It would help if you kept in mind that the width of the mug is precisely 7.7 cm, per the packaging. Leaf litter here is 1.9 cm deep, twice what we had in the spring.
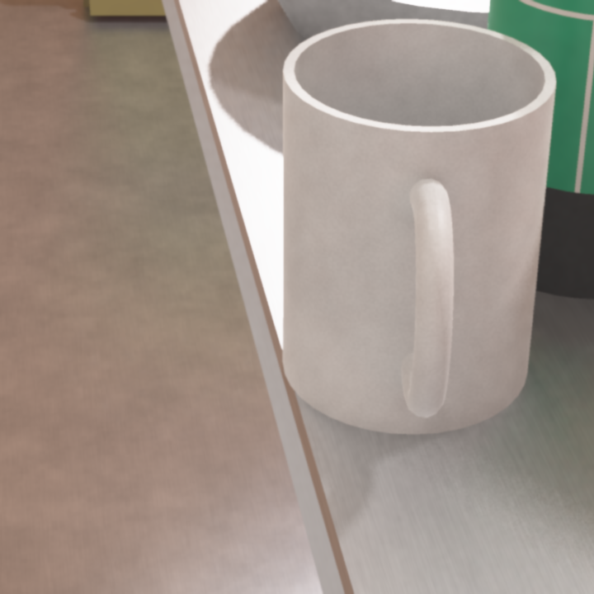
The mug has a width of 7.7 cm.
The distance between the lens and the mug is 45 cm.
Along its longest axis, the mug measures 12.8 cm.
